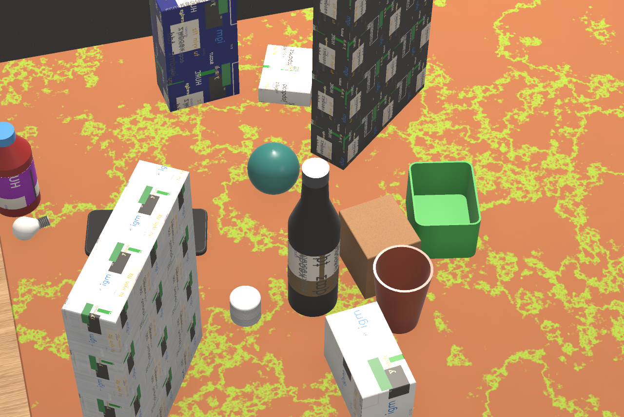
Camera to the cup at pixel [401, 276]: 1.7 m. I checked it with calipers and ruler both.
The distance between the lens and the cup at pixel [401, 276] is 1.7 m.
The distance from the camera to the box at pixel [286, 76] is 1.95 m.
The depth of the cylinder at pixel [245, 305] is 1.68 m.
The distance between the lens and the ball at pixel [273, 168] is 1.8 m.
